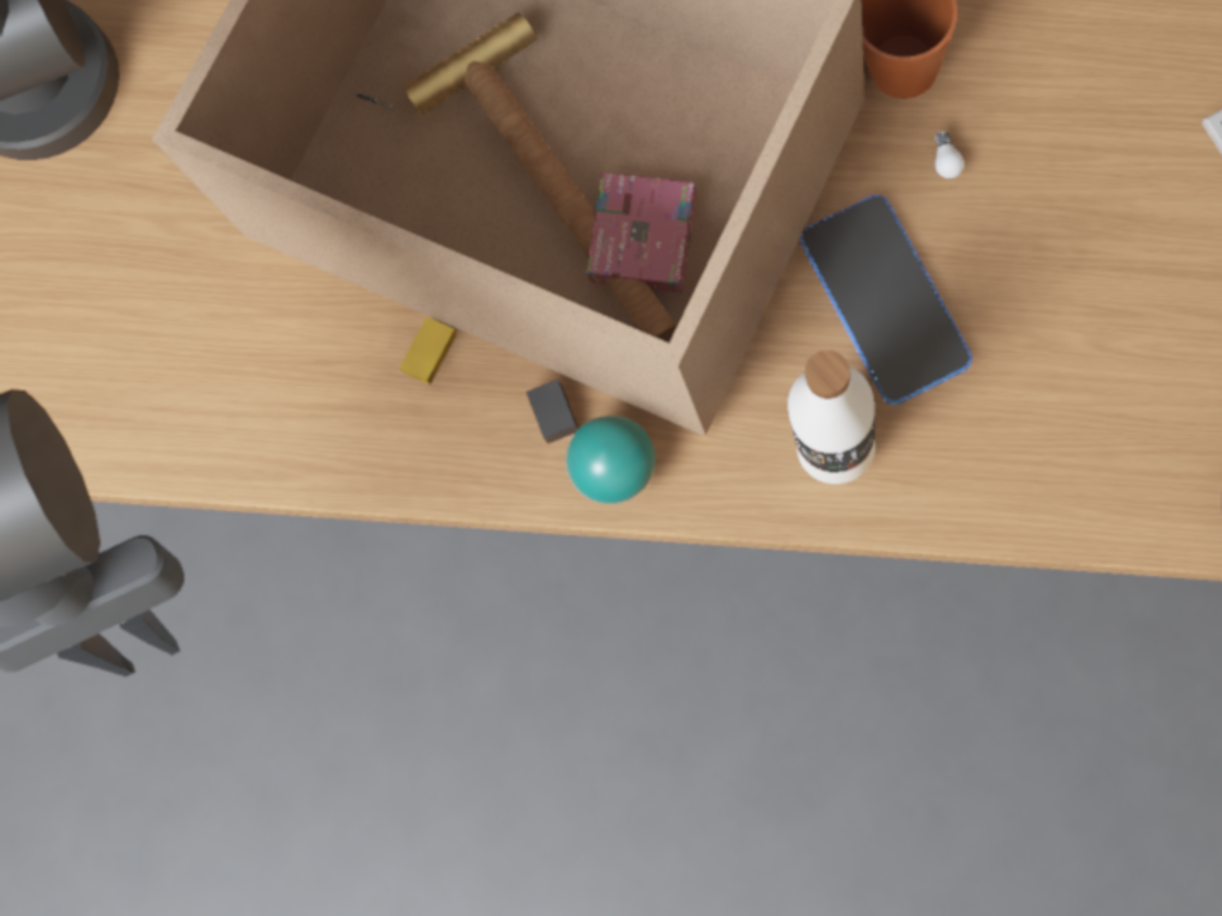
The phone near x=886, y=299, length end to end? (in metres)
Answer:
0.16
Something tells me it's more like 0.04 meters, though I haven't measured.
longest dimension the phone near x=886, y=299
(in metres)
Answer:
0.16
